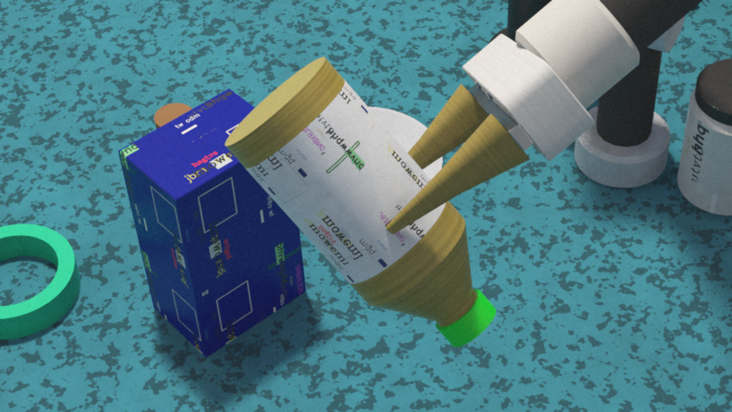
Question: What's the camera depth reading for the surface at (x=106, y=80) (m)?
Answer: 1.286 m

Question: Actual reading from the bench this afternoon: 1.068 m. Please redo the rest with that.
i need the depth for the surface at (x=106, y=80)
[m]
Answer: 1.068 m

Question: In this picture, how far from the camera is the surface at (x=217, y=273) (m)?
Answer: 0.828 m

